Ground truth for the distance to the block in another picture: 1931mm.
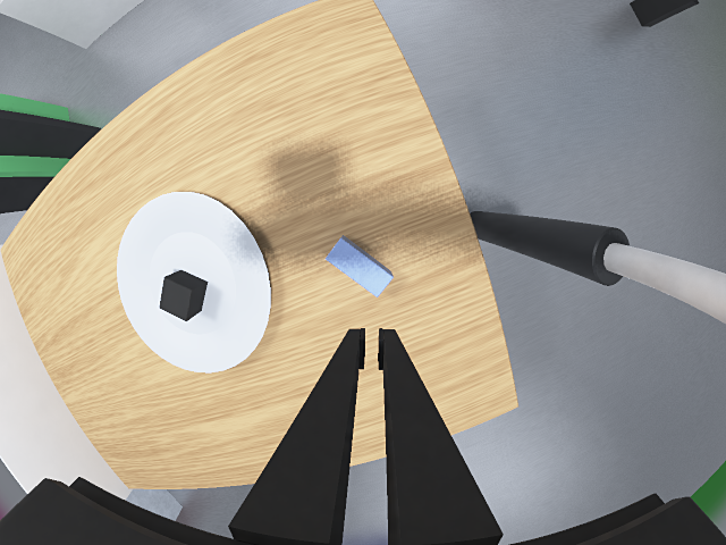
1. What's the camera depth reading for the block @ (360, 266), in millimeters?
358mm
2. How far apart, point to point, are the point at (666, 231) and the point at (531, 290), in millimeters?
853mm
